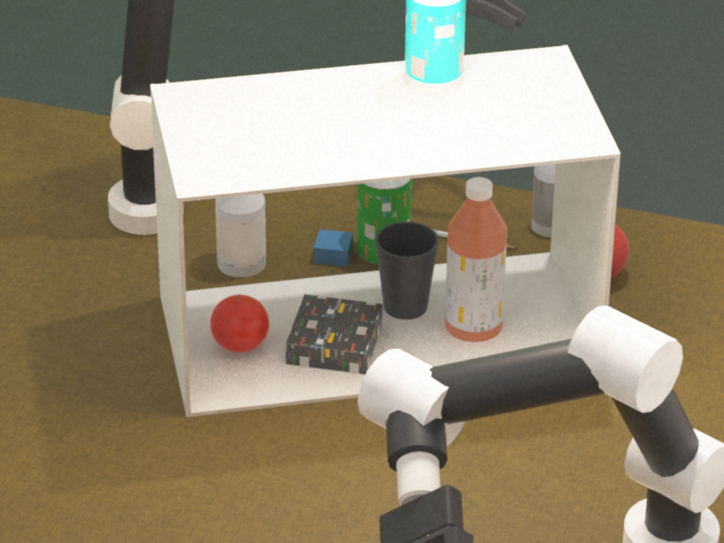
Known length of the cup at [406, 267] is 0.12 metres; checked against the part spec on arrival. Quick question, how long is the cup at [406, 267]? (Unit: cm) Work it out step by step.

Real size: about 12.0 cm (your figure)
There's nothing to calculate: the length is 12.0 cm.
